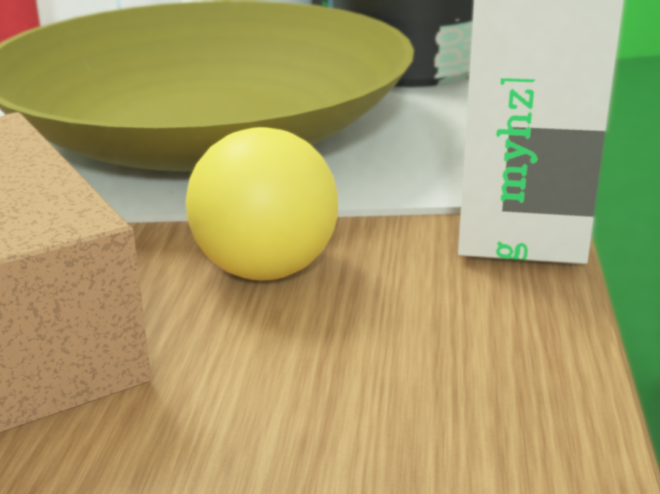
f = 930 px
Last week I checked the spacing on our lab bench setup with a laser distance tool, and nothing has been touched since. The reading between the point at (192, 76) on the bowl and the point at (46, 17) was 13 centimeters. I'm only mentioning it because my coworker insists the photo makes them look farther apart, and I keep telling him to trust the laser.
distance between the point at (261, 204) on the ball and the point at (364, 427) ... 7 centimeters.
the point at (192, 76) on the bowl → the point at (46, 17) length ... 13 centimeters.
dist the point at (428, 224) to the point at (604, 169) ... 210.6 centimeters.
